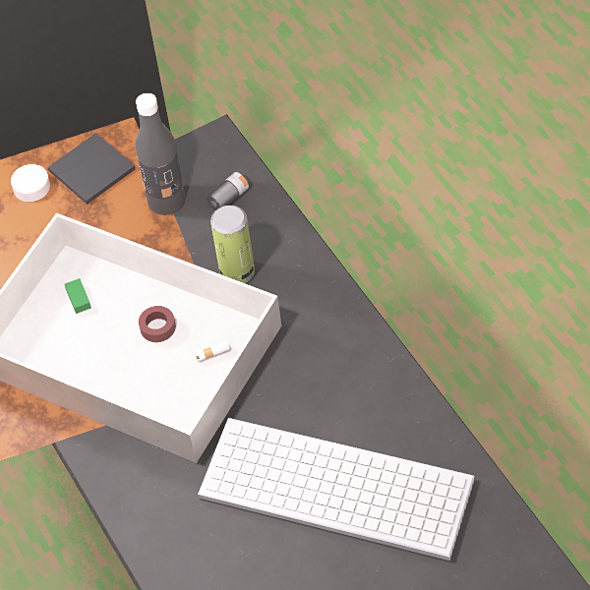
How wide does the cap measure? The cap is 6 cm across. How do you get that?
Actual size ≈ 6.0 cm (as stated)
Answer: 6.0 cm
